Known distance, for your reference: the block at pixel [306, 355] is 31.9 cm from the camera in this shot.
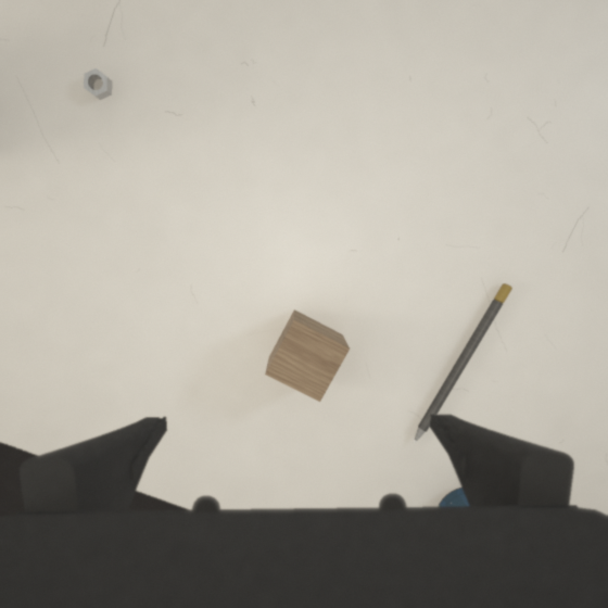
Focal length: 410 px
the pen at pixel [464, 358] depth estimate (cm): 36.5
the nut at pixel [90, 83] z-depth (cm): 32.6
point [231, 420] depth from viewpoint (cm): 37.8
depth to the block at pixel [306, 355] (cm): 31.9
